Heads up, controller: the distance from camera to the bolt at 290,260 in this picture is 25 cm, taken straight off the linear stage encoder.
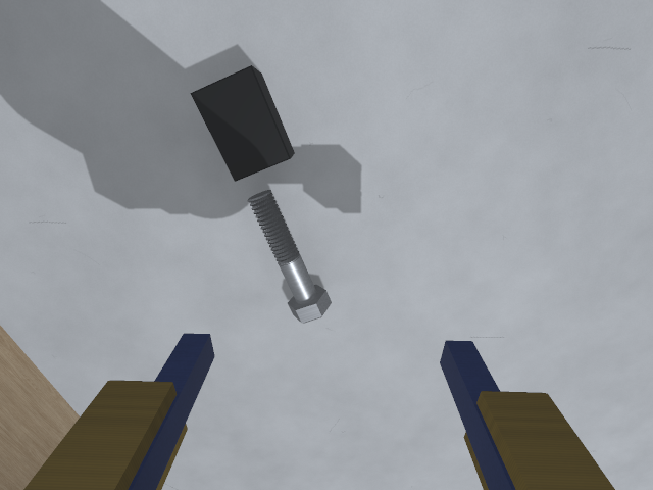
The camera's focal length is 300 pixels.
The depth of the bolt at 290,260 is 25 cm.
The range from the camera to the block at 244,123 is 19.7 cm.
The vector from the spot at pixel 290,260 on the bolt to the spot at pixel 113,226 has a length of 15.7 cm.
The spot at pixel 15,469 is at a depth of 171.4 cm.
